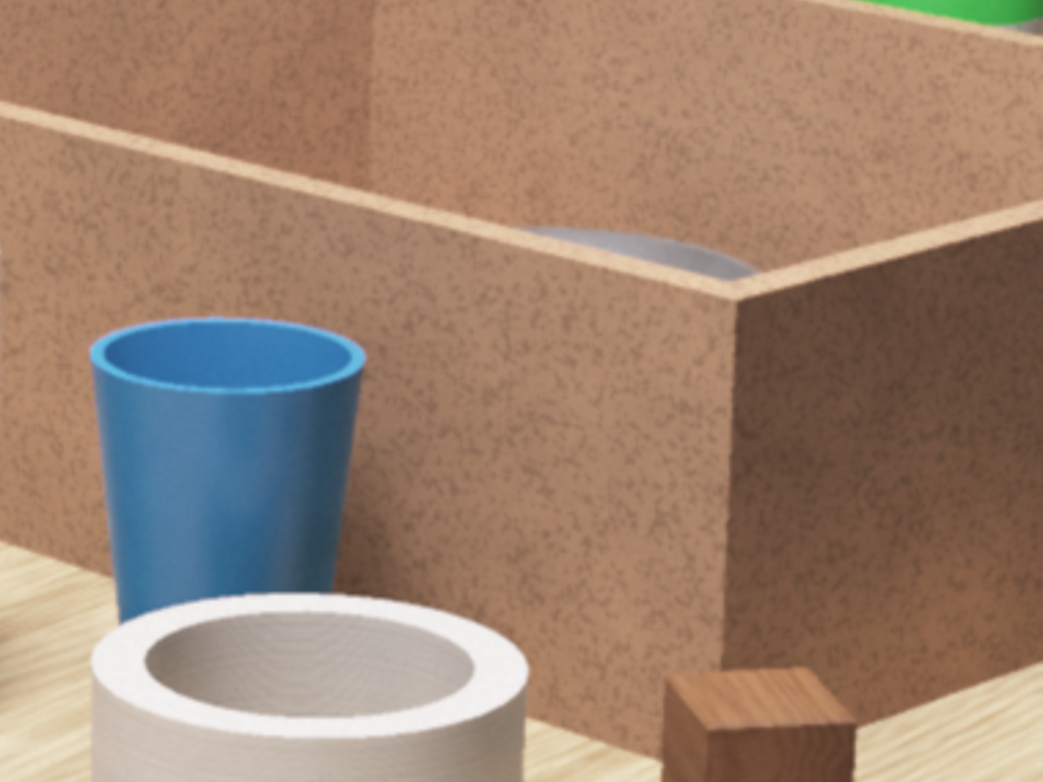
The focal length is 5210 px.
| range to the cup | 1.25m |
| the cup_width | 0.06m |
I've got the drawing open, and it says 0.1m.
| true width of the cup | 0.1m |
